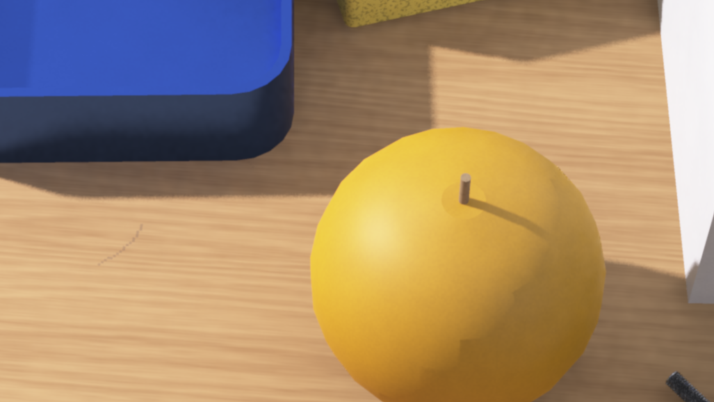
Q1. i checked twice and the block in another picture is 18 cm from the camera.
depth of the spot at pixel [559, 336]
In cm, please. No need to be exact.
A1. 50

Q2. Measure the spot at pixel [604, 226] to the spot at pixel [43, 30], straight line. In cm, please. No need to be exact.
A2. 18

